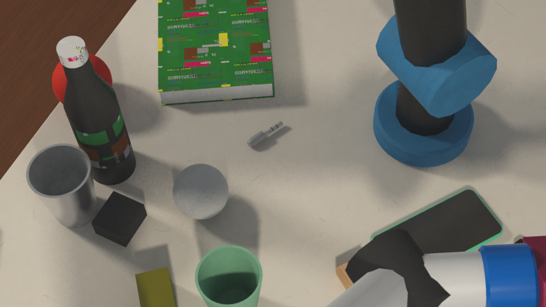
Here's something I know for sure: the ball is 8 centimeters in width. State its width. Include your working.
Actual span = 8.0 cm (from the question)
No estimate is needed, so the answer is 8.0 cm.
